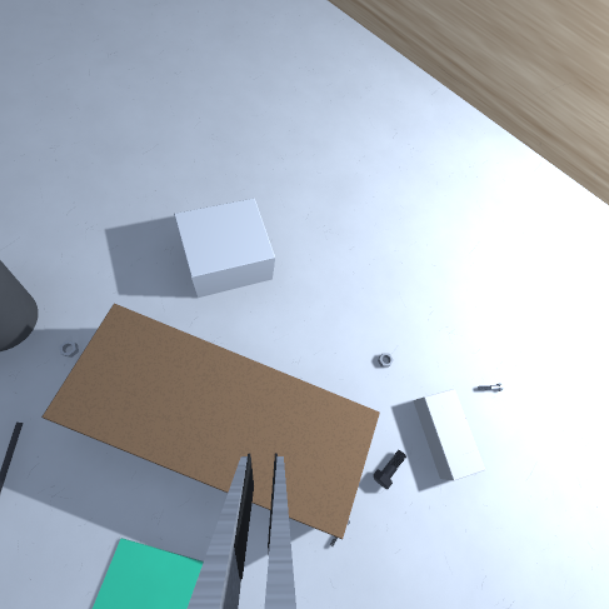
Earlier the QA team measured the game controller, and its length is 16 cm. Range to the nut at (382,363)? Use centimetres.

36.6 cm.

